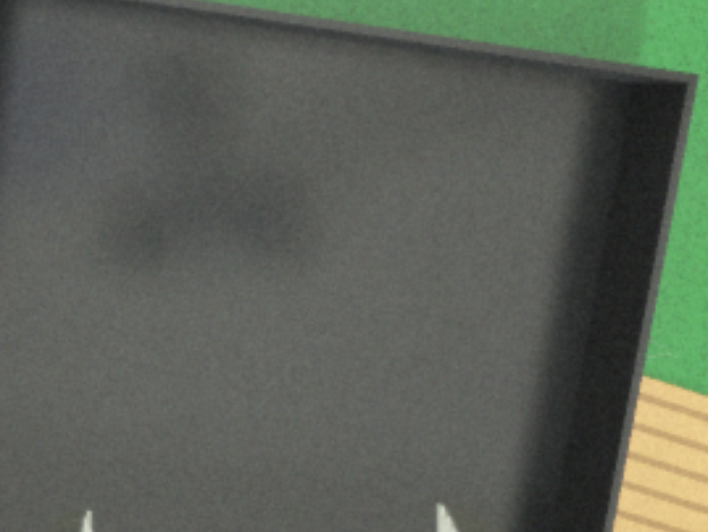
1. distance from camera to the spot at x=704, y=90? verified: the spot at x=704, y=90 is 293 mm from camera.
293 mm
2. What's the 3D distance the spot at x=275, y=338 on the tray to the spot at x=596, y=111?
128 mm
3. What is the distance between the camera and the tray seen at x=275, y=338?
278 mm
